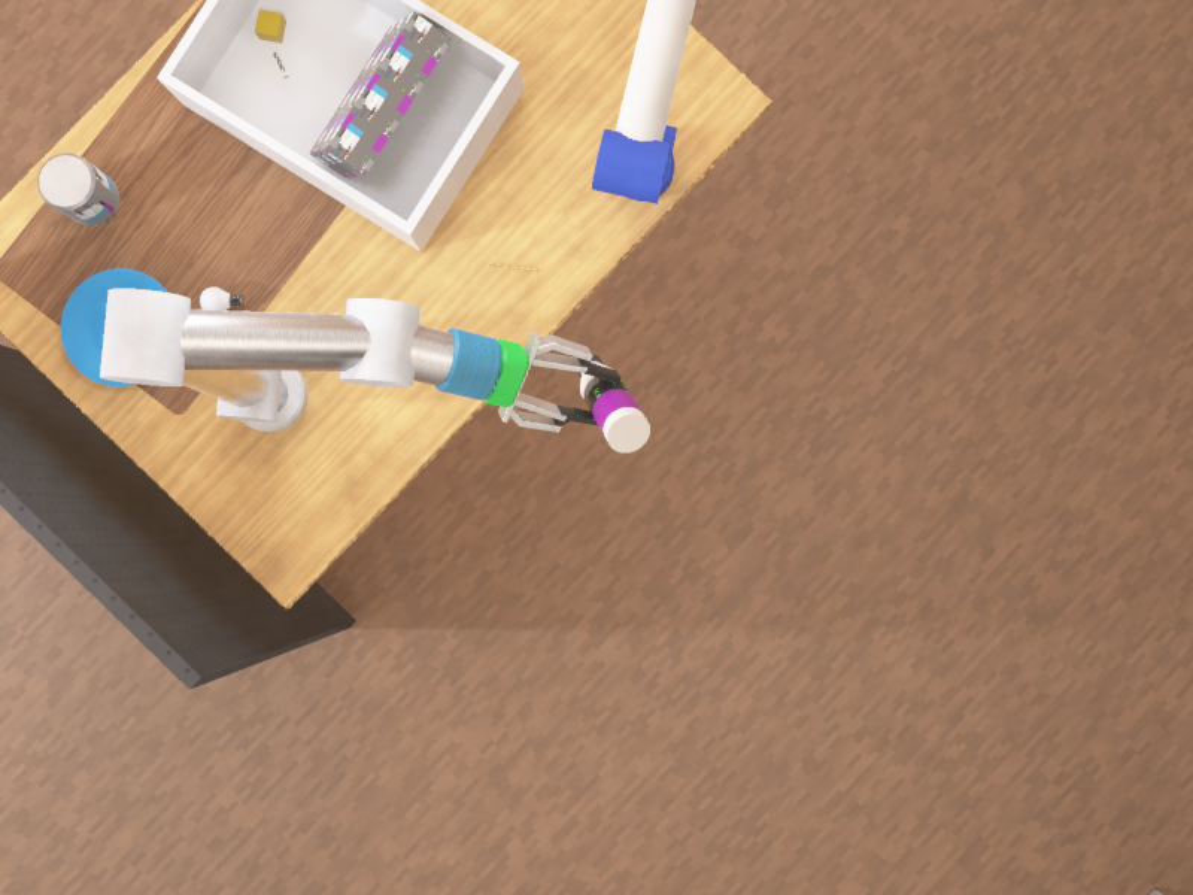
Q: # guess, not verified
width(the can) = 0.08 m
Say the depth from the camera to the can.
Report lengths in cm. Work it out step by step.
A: Actual size ≈ 7.2 cm
Edges: (64, 214), (93, 165)
Apparent size = sqrt((93 - 64)^2 + (214 - 165)^2) = 57 px
Focal length ≈ 1530 px
Depth = focal length * actual size / apparent size = 1530 * 7.2 / 57 = 193.3 cm
